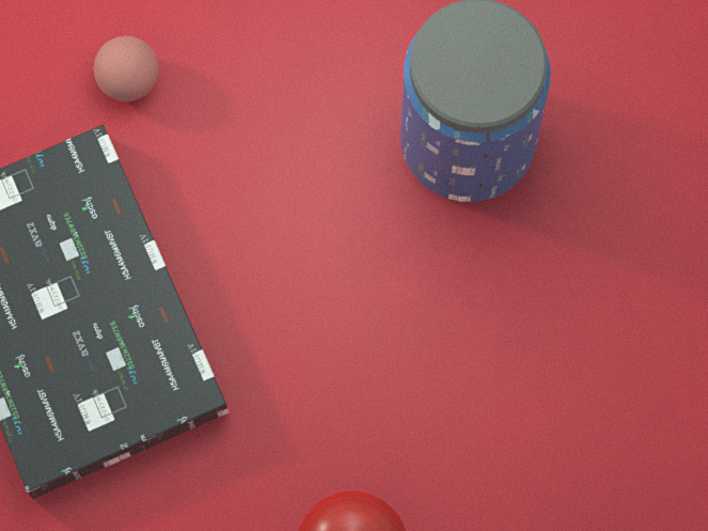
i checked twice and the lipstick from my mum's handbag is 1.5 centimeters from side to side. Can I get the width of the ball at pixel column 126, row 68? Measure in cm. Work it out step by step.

Depth ≈ 151.4 cm
Opposite edges: (94, 68), (158, 68)
Size in the image = 158 - 94 = 64 px
Focal length ≈ 2330 px
Actual size = depth × size in the image / focal length = 151.4 × 64 / 2330 = 4.2 cm
